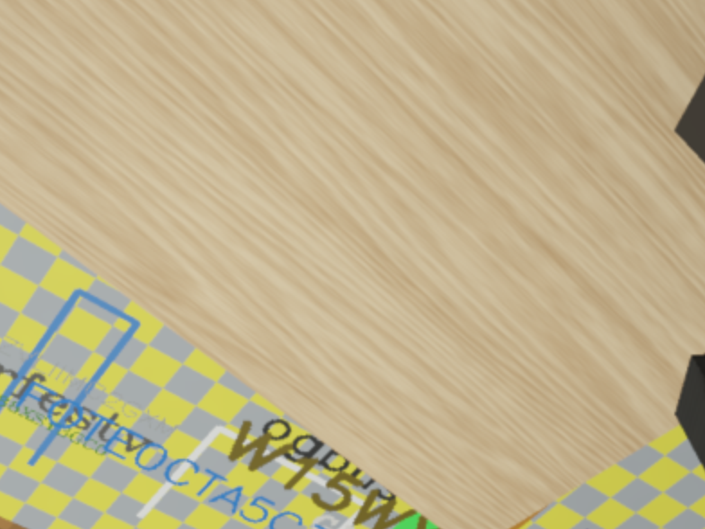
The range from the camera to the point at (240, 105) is 231 mm.
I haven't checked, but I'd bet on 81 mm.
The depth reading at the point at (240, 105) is 231 mm.
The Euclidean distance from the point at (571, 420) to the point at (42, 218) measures 199 mm.
